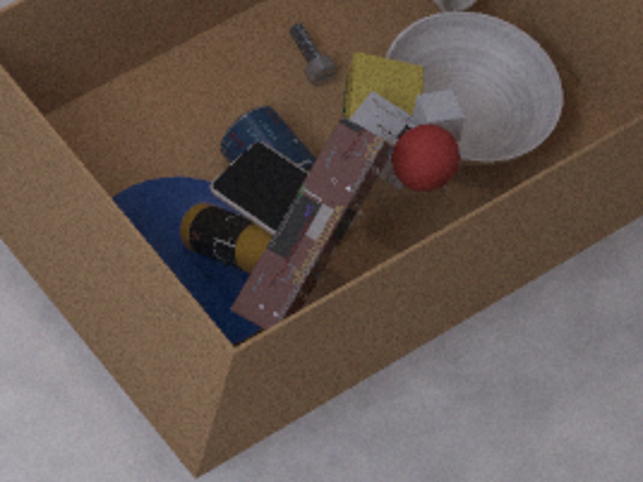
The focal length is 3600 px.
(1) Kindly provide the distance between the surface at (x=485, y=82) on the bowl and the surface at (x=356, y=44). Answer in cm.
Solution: About 13 centimetres.
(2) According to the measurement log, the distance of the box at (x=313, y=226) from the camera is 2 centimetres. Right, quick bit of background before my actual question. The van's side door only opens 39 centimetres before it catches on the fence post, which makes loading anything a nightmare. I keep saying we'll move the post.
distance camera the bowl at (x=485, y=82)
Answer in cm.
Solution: About 355 centimetres.
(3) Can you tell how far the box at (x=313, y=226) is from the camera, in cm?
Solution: 2 centimetres can't be right. It looks like about 320 centimetres.
